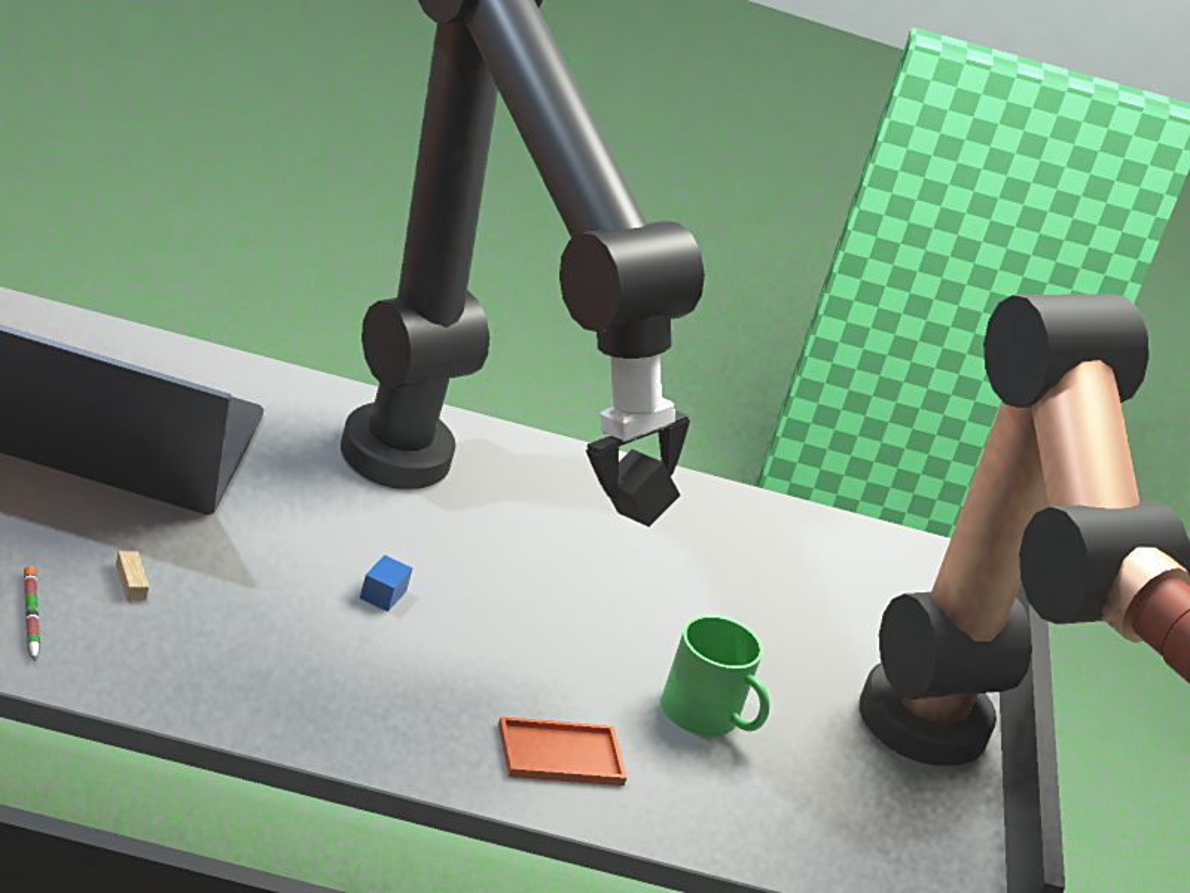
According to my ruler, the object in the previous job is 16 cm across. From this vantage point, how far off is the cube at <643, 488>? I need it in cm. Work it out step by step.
Actual size ≈ 6.6 cm
Opposite edges: (617, 510), (664, 464)
Apparent size = √((664 − 617)² + (510 − 464)²) = 66 px
Focal length ≈ 2880 px
Depth = focal length × actual size ÷ apparent size = 2880 × 6.6 ÷ 66 = 288.0 cm
